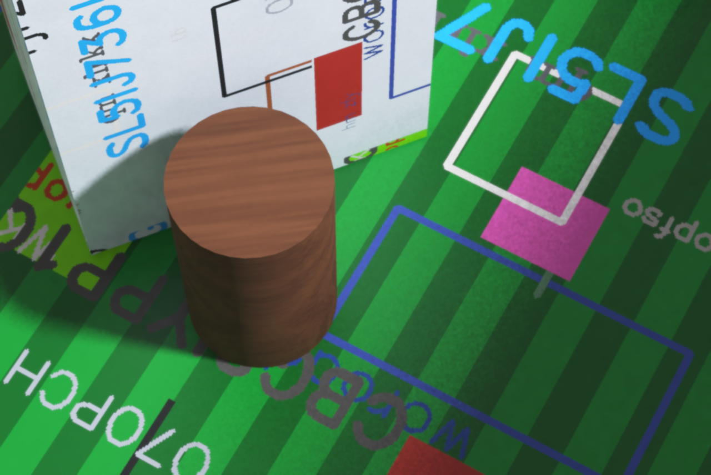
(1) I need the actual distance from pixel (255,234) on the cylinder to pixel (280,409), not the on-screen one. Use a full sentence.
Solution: The 3D distance between pixel (255,234) on the cylinder and pixel (280,409) comes to 6.9 centimeters.
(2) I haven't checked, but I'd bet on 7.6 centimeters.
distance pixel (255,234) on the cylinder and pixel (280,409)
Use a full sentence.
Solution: Taking depth into account, pixel (255,234) on the cylinder and pixel (280,409) are 6.9 centimeters apart.
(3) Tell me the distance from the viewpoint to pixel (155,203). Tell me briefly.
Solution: Pixel (155,203) is at a depth of 46.5 centimeters.
